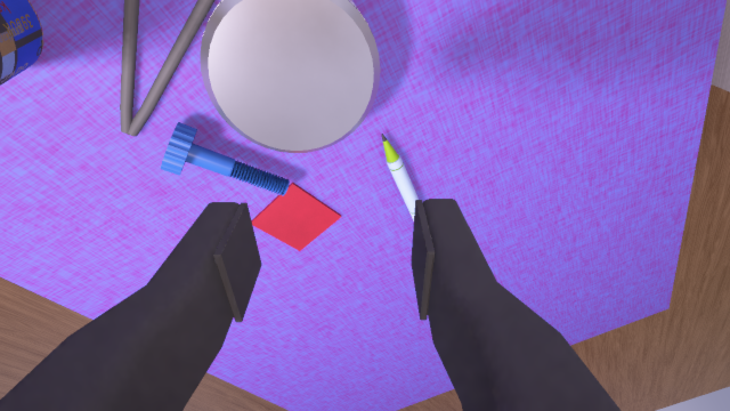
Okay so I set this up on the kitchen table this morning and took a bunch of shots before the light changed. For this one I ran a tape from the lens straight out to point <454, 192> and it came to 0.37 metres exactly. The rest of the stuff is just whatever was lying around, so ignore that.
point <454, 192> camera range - 0.37 metres
